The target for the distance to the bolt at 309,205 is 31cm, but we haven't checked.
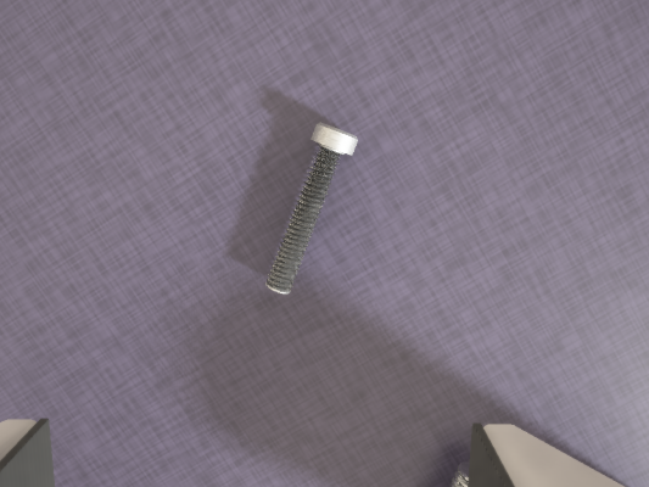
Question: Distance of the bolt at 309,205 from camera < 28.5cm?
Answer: yes

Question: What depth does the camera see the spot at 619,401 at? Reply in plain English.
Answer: In camera coordinates, the spot at 619,401 has a depth of 26cm.

